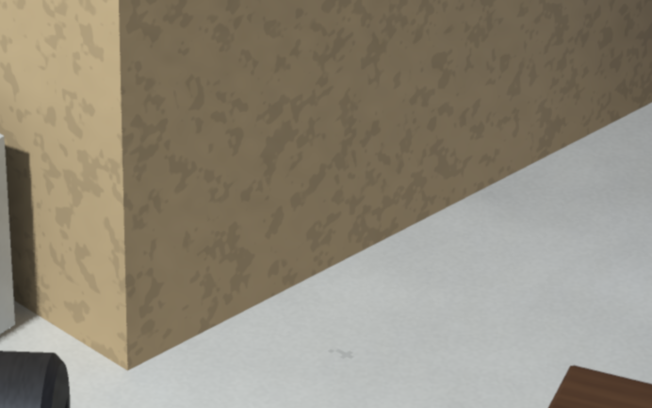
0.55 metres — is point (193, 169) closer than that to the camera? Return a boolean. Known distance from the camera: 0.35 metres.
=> True
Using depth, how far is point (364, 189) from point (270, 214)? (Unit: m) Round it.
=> 0.03
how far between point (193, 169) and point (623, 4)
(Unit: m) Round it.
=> 0.14
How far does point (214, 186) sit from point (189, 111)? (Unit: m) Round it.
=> 0.02
